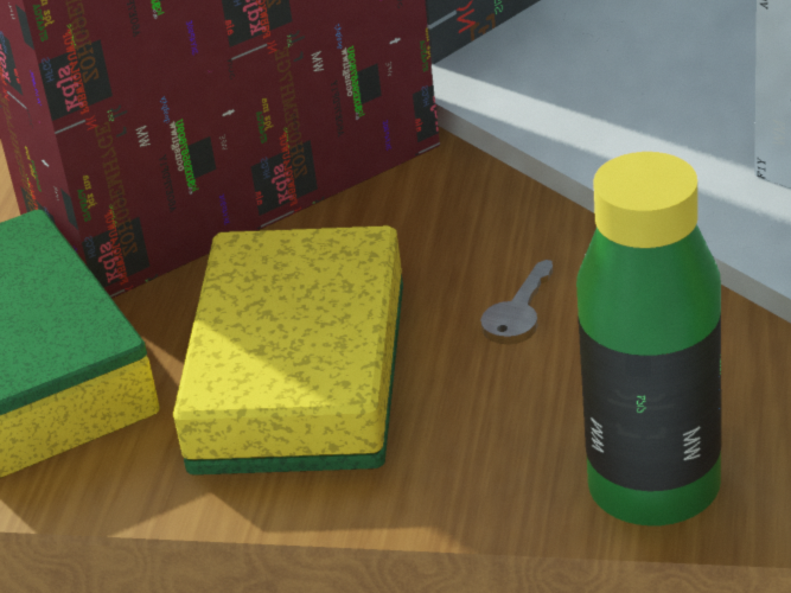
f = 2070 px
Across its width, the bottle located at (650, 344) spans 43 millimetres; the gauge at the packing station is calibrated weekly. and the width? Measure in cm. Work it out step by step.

Actual size = 4.3 cm (your figure)
There's nothing to calculate: the width is 4.3 cm.
